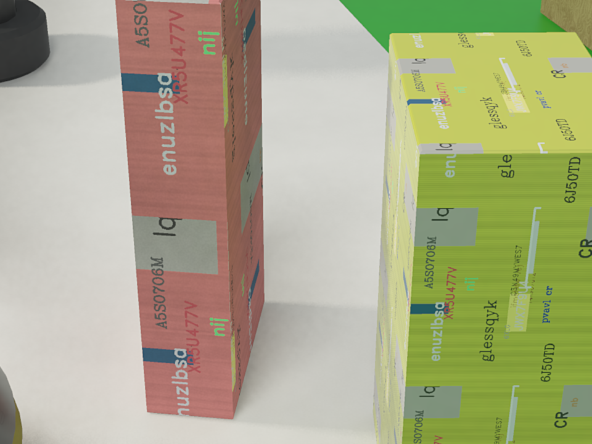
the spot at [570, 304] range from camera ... 0.36 m
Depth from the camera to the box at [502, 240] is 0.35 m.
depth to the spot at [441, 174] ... 0.34 m
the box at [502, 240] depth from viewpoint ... 0.35 m
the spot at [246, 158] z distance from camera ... 0.49 m
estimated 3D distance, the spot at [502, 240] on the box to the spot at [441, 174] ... 0.03 m
